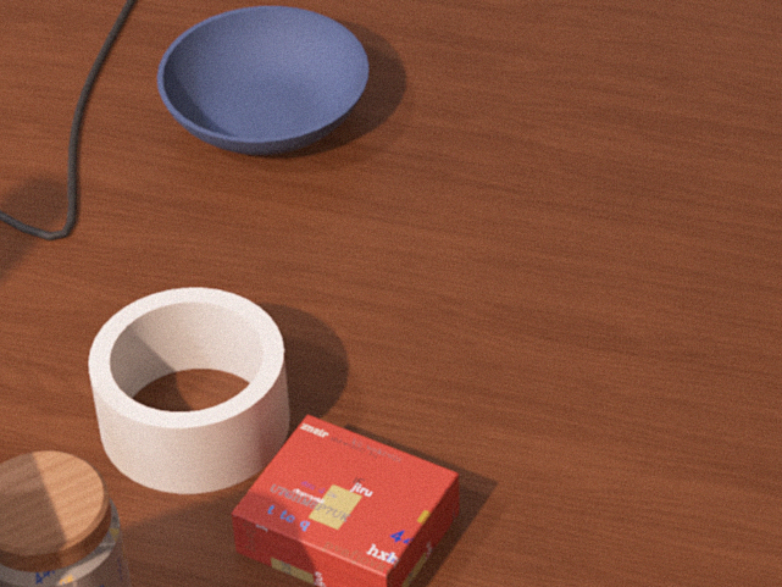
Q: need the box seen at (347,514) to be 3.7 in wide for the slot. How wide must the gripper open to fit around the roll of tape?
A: Close to 3.7 in.
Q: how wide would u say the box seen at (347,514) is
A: I'd estimate 3.5 in.
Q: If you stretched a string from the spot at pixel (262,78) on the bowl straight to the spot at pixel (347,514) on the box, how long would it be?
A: About 14.1 in apart.
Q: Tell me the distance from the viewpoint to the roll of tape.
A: 50.3 in.
